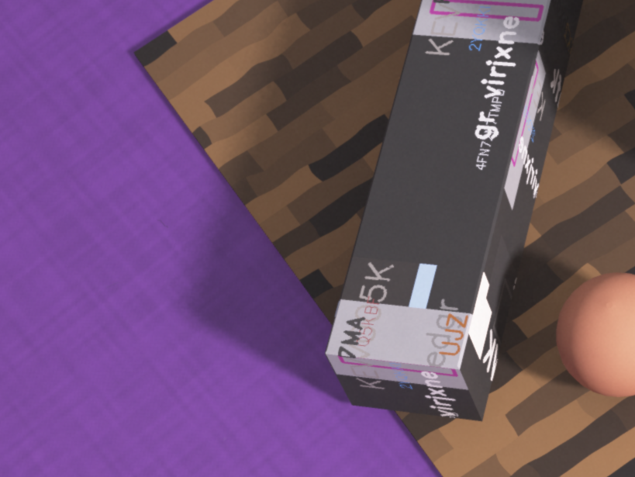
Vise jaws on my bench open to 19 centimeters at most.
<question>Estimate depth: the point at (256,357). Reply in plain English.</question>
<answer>86.8 centimeters.</answer>
